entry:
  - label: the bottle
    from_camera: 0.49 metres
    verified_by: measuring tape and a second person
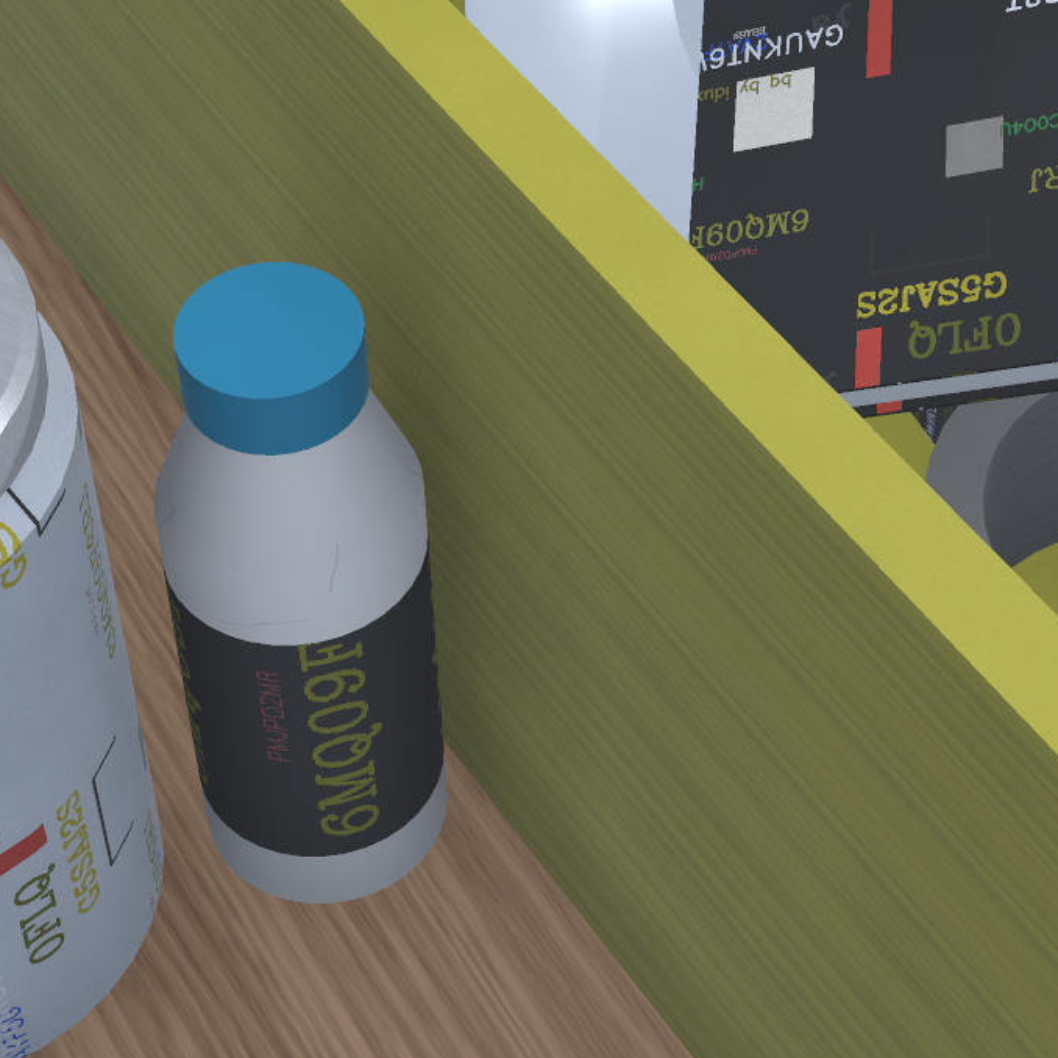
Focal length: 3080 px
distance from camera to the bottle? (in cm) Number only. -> 49
